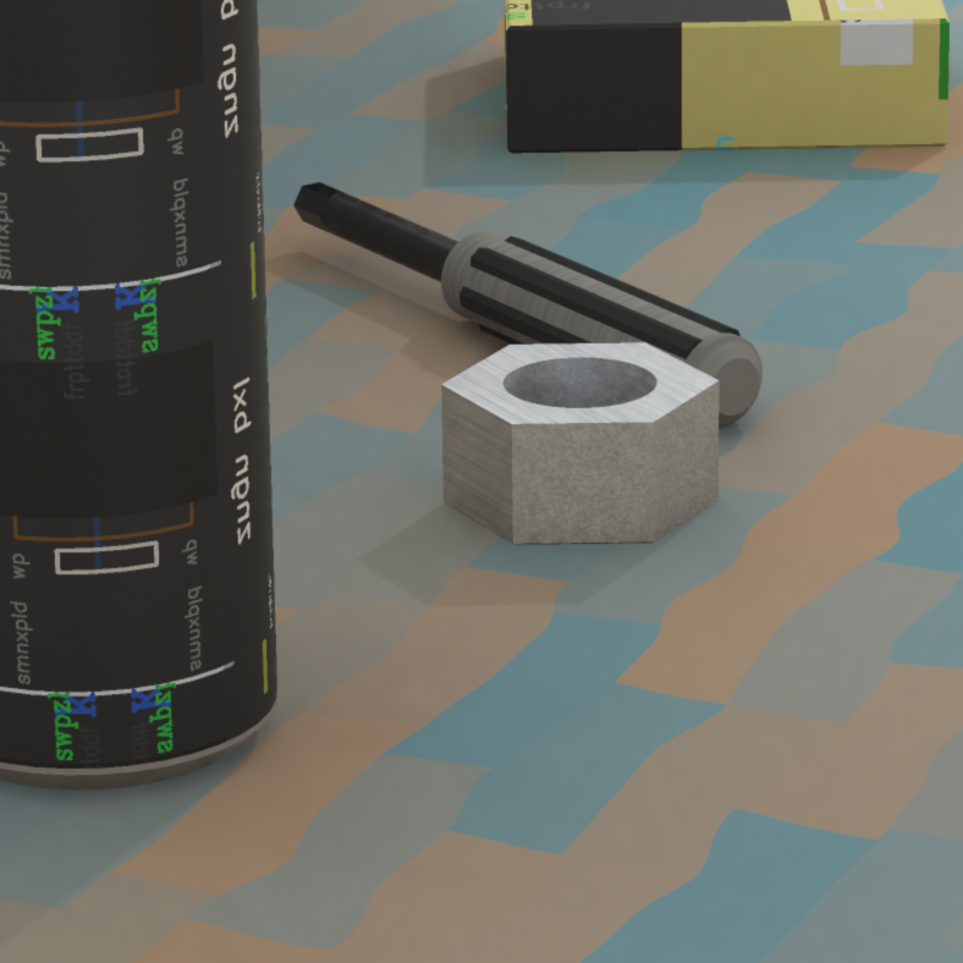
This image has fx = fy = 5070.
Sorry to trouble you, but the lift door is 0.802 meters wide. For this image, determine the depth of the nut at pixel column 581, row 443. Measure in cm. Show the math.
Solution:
True span ≈ 4.4 cm
Edge pixels: (443, 445), (718, 441)
Span in the image = √((718 − 443)² + (445 − 441)²) = 275 px
Distance from the camera = focal length × true span / span in the image = 5070 × 4.4 / 275 = 81.1 cm
